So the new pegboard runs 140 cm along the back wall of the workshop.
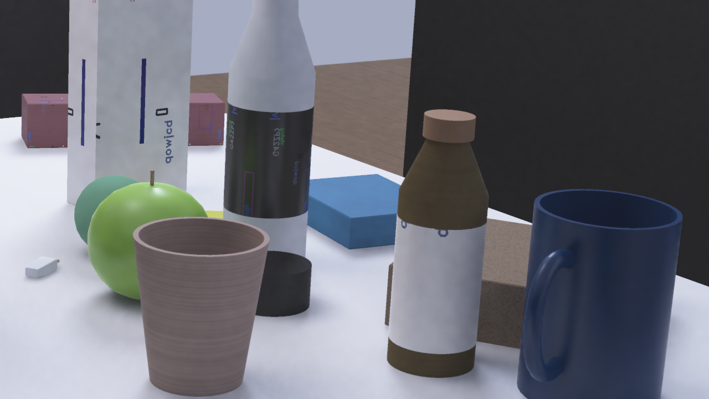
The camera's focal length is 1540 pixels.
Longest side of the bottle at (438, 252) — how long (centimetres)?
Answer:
15.7 cm
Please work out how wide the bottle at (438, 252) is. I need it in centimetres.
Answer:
5.2 cm
